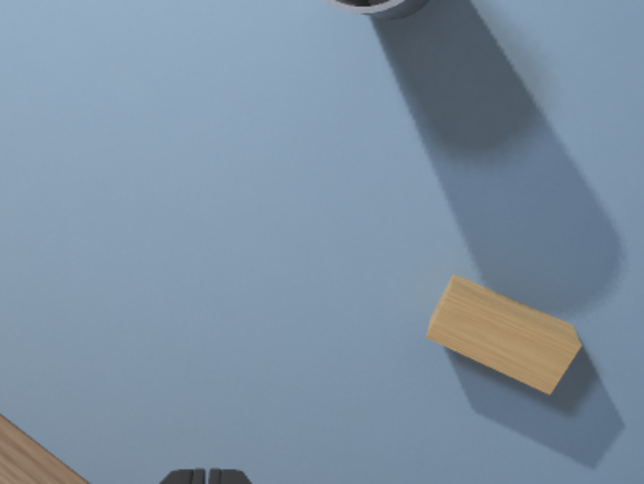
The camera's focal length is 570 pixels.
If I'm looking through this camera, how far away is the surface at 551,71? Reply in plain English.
Somewhere near 35.5 cm.
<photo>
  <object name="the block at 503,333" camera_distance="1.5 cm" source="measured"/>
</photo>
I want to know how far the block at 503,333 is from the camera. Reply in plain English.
It looks closer to 35.7 cm, so I'd double-check that 1.5 cm.
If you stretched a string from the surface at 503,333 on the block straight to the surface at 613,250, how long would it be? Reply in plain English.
~8.2 cm
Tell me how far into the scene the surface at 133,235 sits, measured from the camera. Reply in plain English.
Maybe 44.7 cm.
